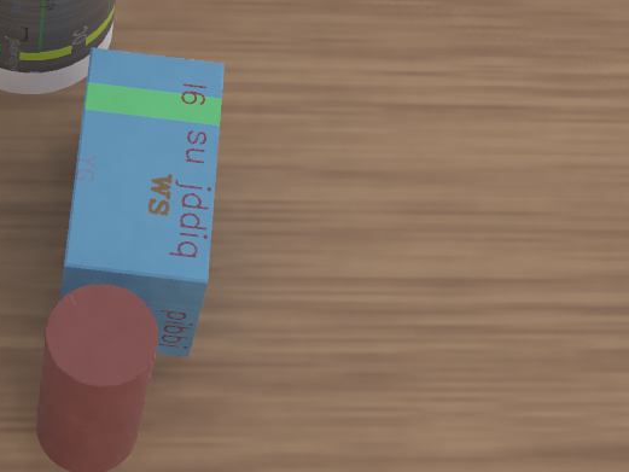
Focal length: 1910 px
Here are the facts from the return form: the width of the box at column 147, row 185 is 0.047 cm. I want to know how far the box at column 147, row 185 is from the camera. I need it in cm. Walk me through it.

0.047 cm can't be right, so I'll go by the picture.
True size ≈ 4.7 cm
Edge pixels: (72, 194), (211, 211)
Apparent size = √((211 - 72)² + (211 - 194)²) = 140 px
Distance from the camera = focal length × true size / apparent size = 1910 × 4.7 / 140 = 64.1 cm
